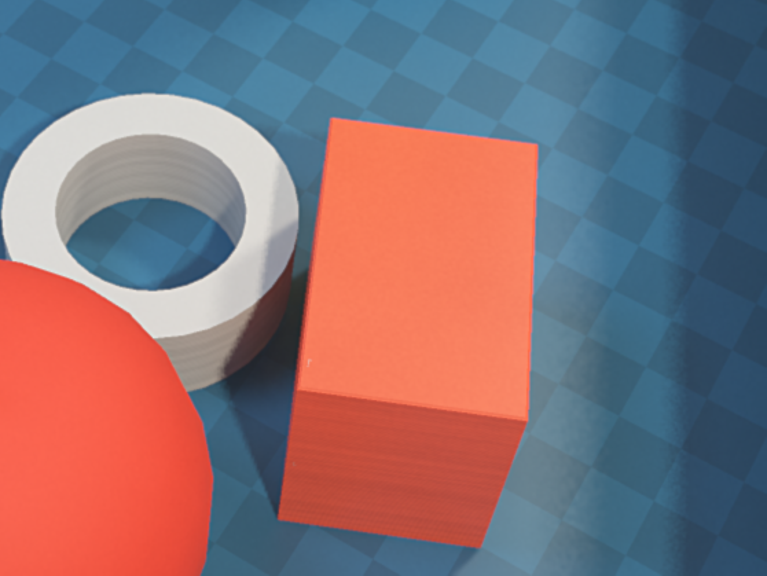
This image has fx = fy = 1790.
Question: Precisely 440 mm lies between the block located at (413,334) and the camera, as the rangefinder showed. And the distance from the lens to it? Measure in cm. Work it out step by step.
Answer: Depth ≈ 44.0 cm (from the question)
Answer: 44.0 cm
